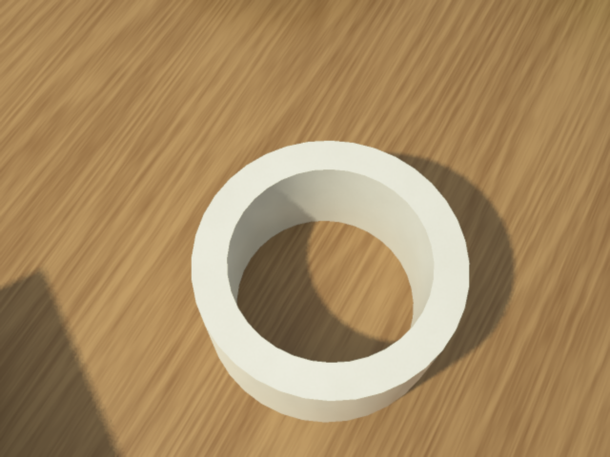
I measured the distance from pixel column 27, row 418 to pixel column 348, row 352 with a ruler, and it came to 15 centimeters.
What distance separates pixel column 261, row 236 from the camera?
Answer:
The depth is 34 centimeters.
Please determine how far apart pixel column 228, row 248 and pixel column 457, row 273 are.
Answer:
9.6 centimeters
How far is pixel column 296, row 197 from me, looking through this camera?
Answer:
It's 32.6 centimeters away.
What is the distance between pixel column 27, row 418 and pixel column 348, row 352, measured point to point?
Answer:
15 centimeters, as you mentioned.
